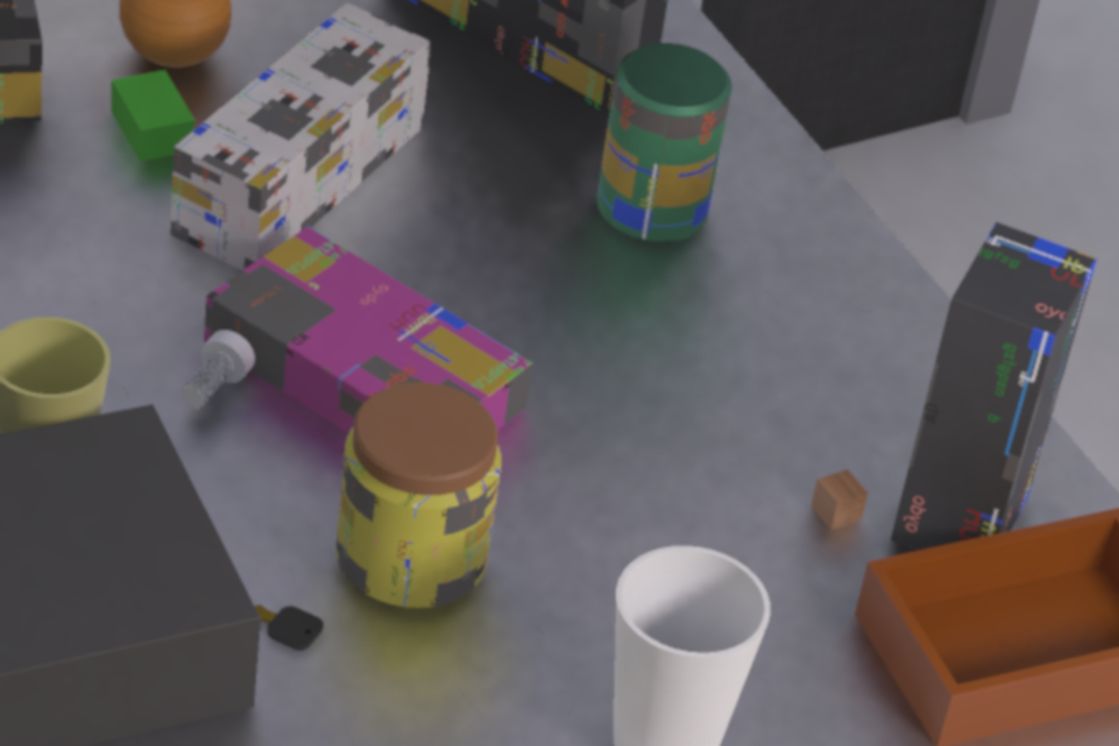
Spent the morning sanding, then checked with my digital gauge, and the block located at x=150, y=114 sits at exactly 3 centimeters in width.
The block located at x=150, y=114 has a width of 3 centimeters.
